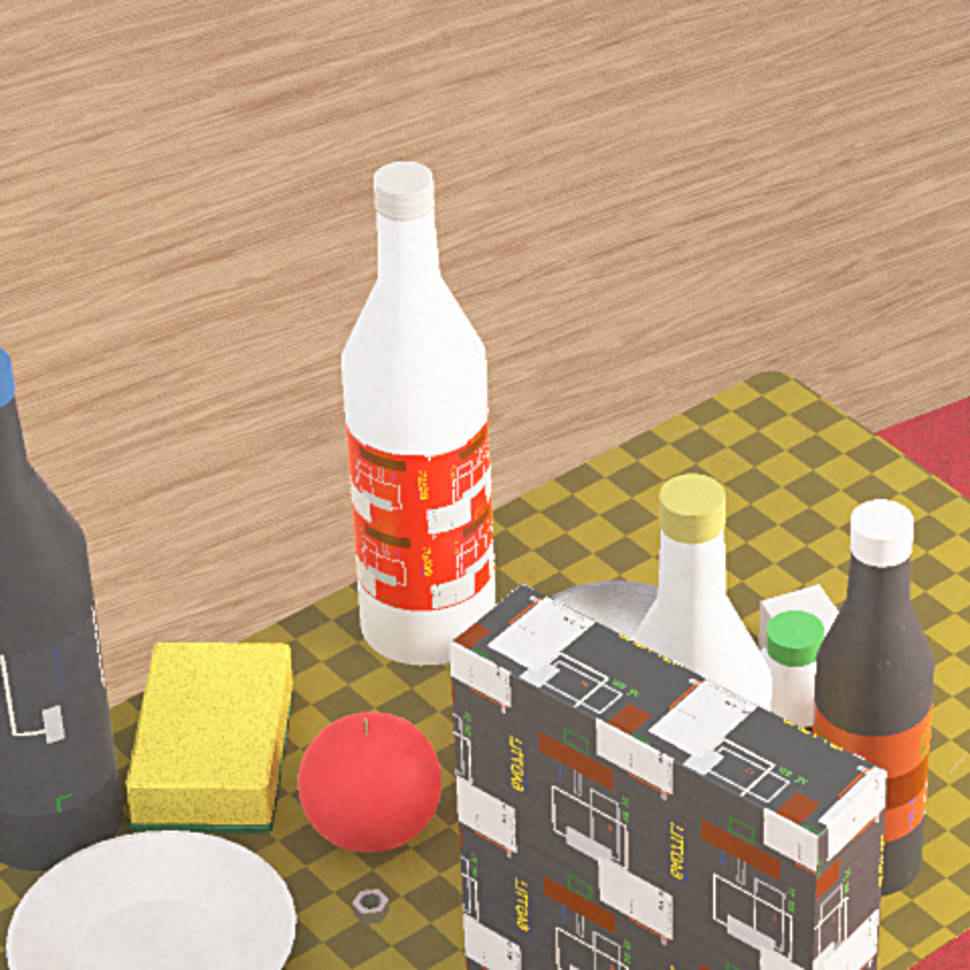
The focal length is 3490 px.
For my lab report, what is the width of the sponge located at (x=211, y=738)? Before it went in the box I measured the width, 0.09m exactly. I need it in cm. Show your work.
Physical size = 9.0 cm (given)
So the width is 9.0 cm.
